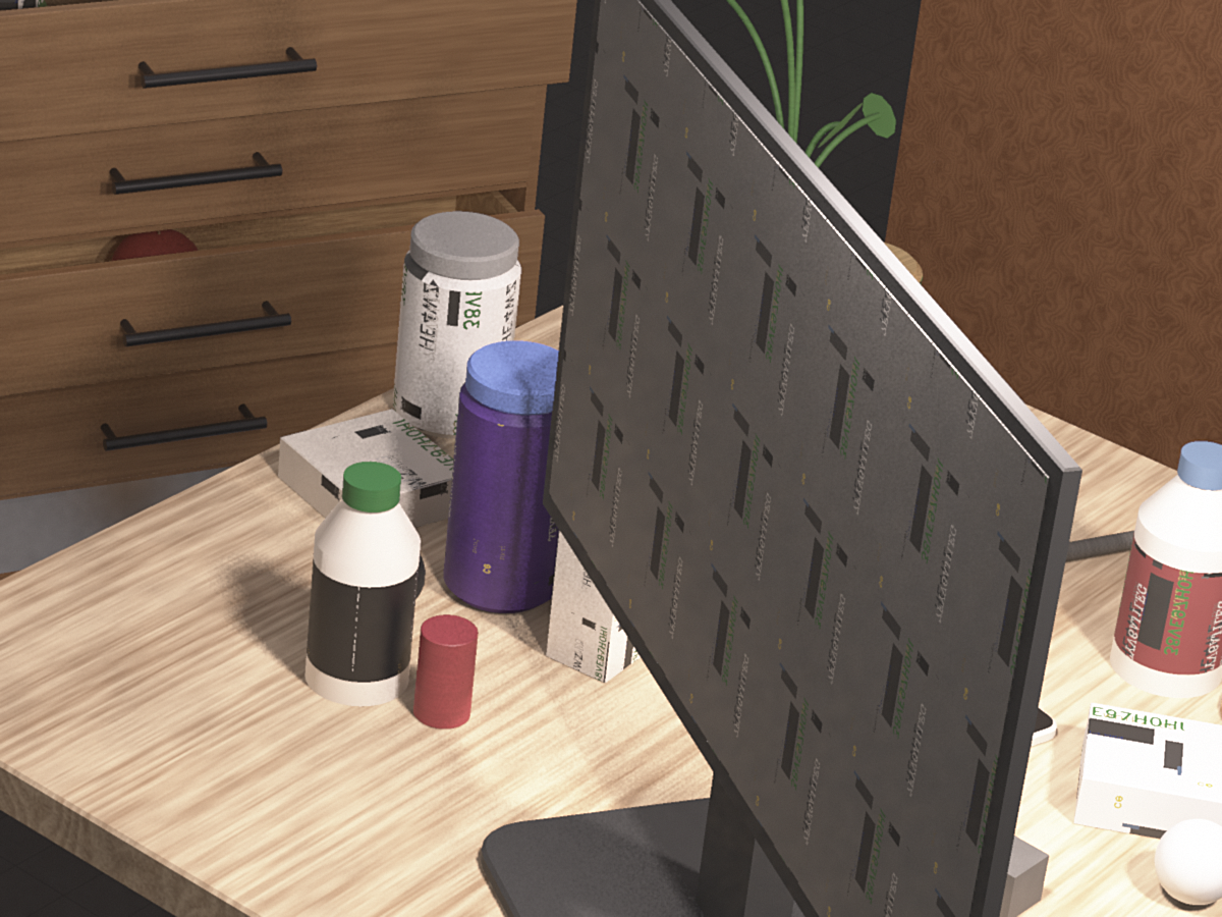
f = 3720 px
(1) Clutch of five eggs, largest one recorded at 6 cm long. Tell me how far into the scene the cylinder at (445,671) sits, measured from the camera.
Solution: 192 cm.
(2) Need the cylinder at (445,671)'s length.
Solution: 6 cm.
